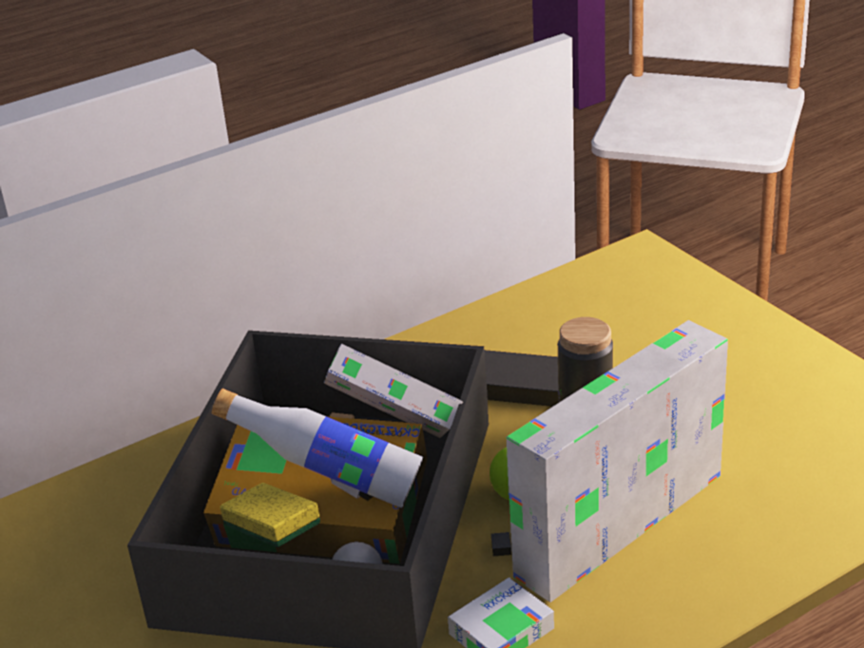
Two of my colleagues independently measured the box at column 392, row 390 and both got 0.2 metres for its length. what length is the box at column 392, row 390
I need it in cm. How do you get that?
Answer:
Physical size = 20.0 cm (from the question)
No estimate is needed, so the answer is 20.0 cm.
